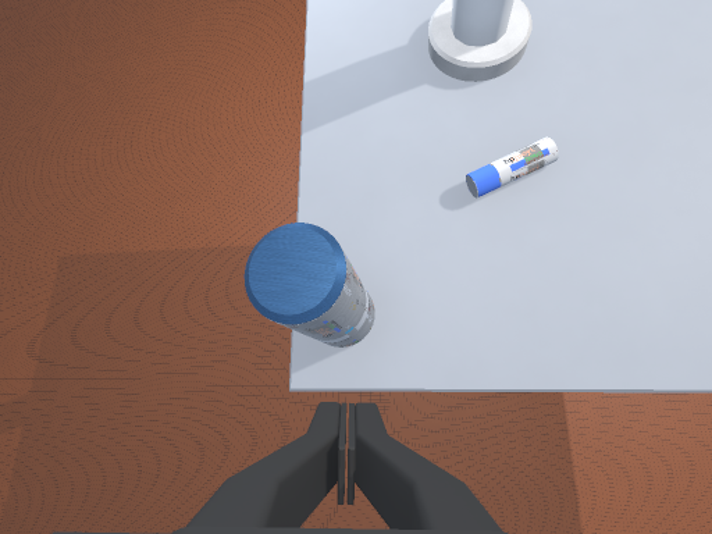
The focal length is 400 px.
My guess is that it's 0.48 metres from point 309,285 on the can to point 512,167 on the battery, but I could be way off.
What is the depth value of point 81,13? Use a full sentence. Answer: Point 81,13 is at a depth of 1.86 metres.
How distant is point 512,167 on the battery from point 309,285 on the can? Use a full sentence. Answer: In the real scene, point 309,285 on the can and point 512,167 on the battery are separated by 0.209 metres, point to point.
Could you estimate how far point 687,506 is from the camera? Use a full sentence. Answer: Point 687,506 sits 0.999 metres from the camera.
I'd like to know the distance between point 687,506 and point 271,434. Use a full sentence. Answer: The Euclidean distance from point 687,506 to point 271,434 measures 1.097 metres.
